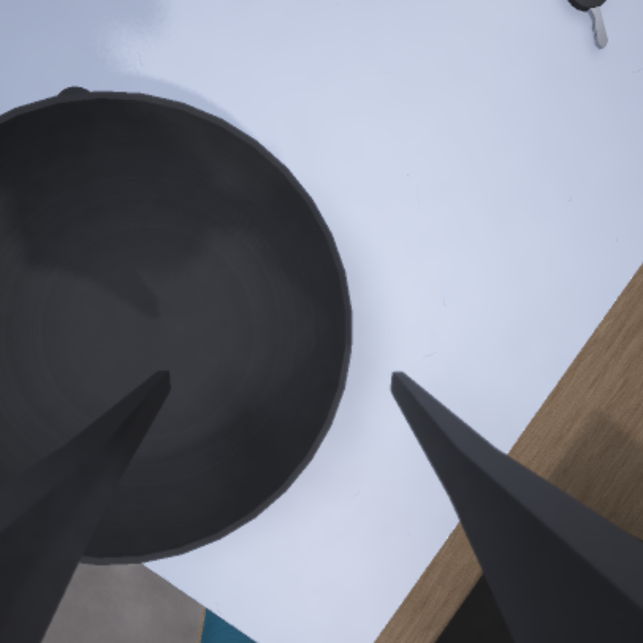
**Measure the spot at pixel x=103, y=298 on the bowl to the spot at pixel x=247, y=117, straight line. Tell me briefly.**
~0.126 m

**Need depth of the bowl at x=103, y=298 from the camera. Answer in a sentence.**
It's about 0.197 m away.

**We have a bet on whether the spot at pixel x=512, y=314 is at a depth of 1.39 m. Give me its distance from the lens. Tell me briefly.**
Estimated at 0.243 m.

